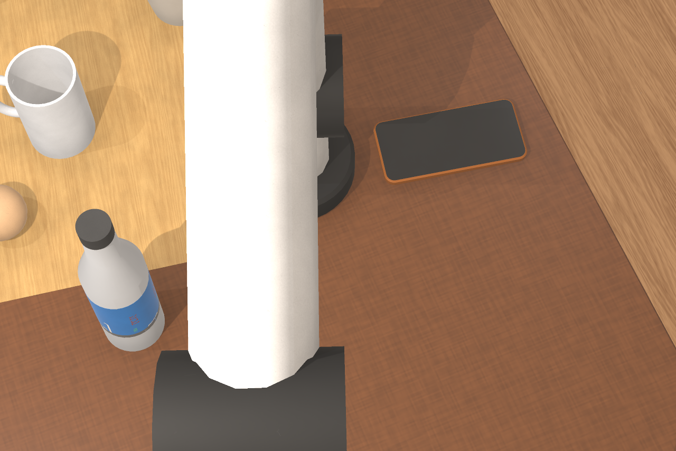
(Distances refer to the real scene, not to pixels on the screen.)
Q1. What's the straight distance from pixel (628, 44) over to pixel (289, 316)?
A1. That's roughly 1920 millimeters.

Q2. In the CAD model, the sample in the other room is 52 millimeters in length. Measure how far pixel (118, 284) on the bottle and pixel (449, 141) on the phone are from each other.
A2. They're about 401 millimeters apart.

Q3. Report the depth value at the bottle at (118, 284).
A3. About 1193 millimeters.

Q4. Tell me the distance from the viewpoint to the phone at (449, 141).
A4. Around 1412 millimeters.

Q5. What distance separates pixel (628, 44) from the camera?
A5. I'd say 2527 millimeters.

